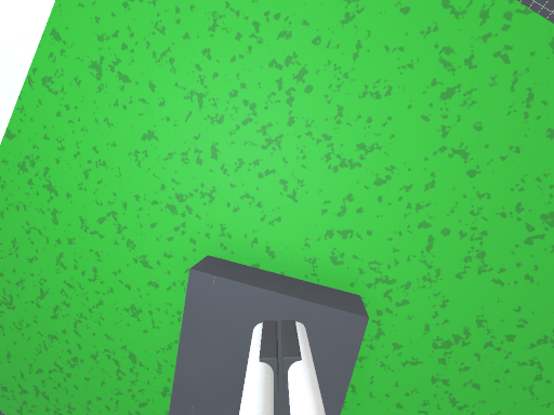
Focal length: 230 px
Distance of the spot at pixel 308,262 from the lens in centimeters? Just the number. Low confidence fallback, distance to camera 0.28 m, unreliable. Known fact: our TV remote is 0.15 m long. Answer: 24.6
